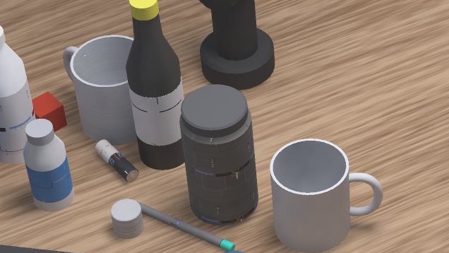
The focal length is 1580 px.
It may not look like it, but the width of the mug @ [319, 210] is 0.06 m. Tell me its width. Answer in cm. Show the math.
Physical span ~ 6.0 cm (your figure)
No estimate is needed, so the answer is 6.0 cm.
